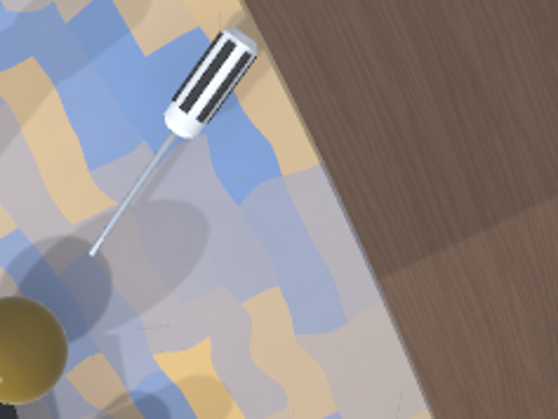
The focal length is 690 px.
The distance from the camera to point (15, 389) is 278 mm.
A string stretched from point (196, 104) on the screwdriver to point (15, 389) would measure 145 mm.
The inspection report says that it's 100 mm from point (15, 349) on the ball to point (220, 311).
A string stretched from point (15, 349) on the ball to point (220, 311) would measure 100 mm.
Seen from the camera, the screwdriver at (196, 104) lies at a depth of 277 mm.
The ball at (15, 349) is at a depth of 275 mm.
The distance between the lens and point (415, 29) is 1158 mm.
